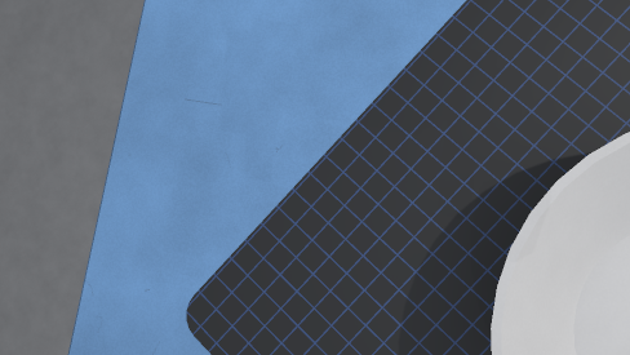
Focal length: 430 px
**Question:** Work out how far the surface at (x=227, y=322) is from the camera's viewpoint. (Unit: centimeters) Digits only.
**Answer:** 16.5

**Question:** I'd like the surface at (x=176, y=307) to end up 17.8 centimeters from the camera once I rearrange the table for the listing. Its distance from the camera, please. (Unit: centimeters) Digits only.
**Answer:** 16.9

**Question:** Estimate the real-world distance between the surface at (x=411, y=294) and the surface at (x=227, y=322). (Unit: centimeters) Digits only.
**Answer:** 7

